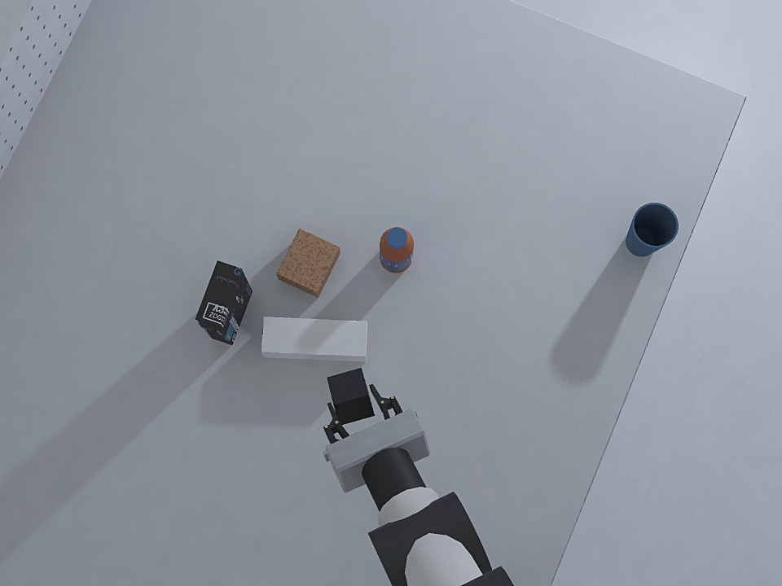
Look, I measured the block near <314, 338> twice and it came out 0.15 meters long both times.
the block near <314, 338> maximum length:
0.15 meters.
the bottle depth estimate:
1.85 meters.
